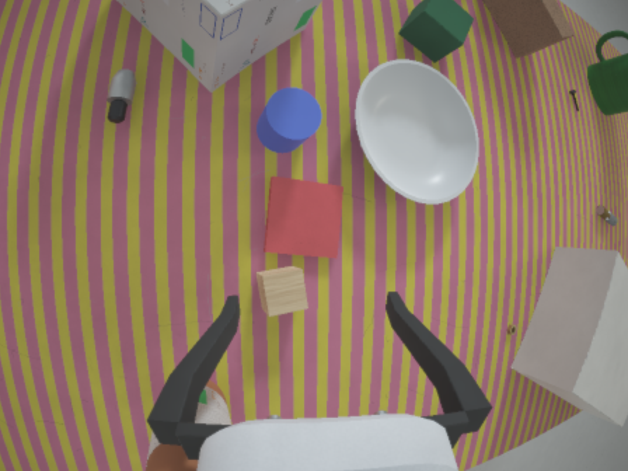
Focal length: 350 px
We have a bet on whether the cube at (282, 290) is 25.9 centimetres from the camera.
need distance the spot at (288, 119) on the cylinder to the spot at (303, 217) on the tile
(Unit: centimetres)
6.6 centimetres

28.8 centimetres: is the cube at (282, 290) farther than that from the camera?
no

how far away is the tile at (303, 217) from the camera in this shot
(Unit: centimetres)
23.5 centimetres

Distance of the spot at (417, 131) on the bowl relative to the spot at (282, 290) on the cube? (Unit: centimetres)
16.5 centimetres

